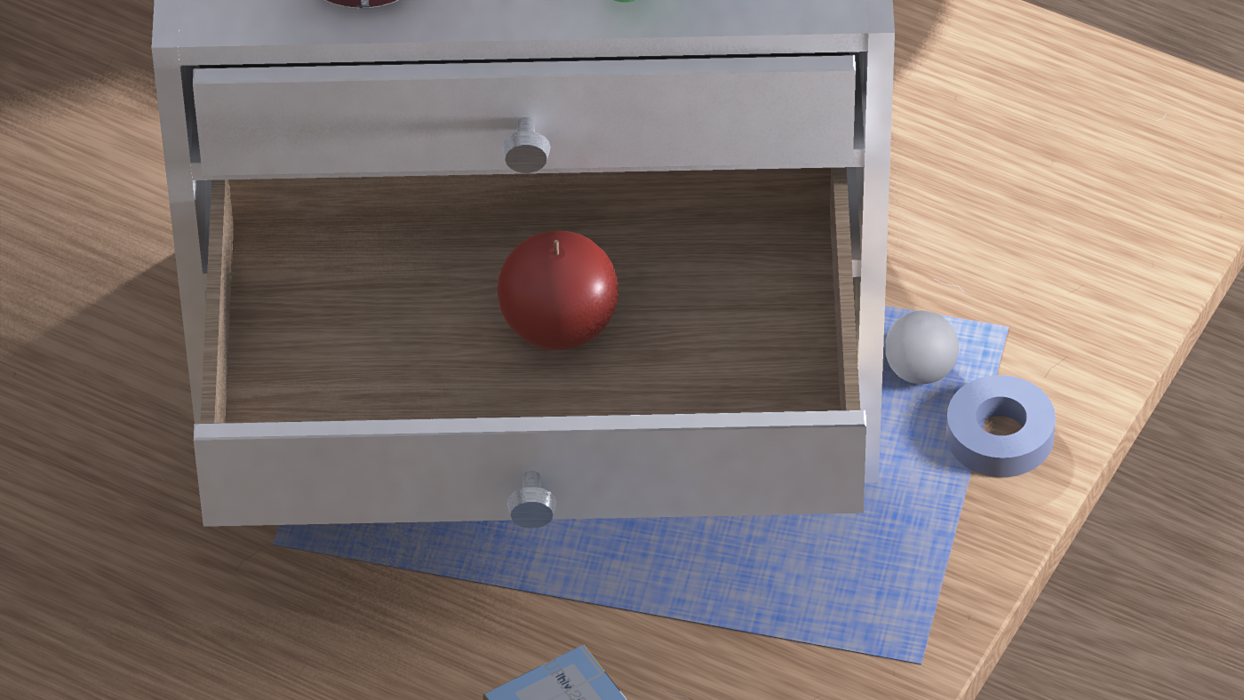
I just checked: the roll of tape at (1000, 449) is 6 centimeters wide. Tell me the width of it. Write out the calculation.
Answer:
Actual size ≈ 6.0 cm (your figure)
There's nothing to calculate: the width is 6.0 cm.
